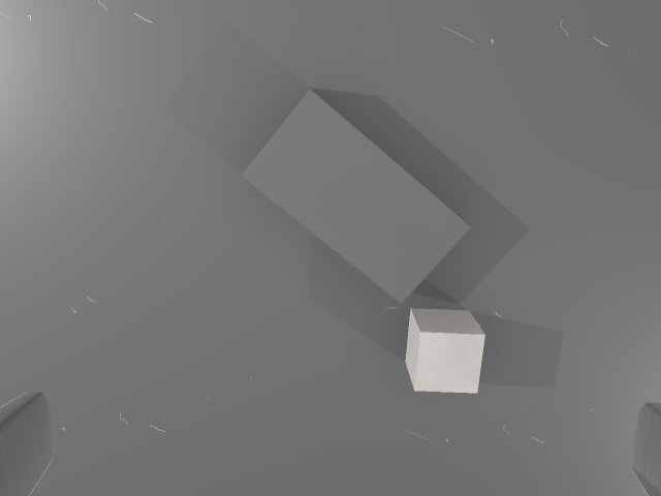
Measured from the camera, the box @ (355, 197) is 0.33 m away.
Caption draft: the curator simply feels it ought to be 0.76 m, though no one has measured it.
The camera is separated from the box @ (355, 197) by 0.33 m.
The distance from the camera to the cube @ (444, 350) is 0.35 m.
